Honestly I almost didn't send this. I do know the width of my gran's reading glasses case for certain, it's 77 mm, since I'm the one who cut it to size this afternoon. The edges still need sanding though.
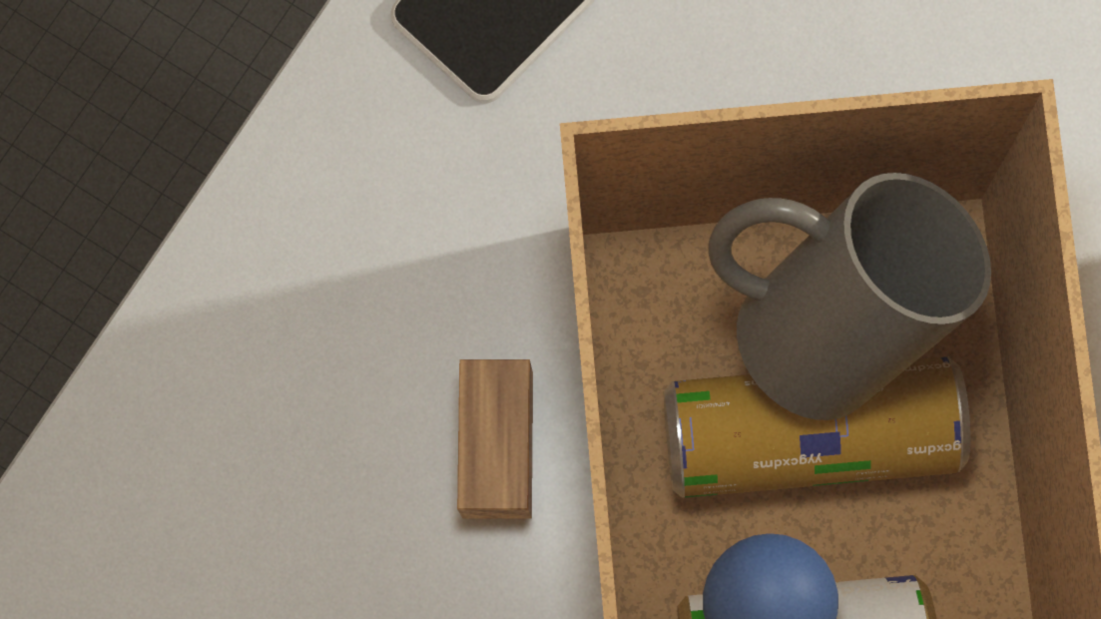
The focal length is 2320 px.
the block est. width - 33 mm.
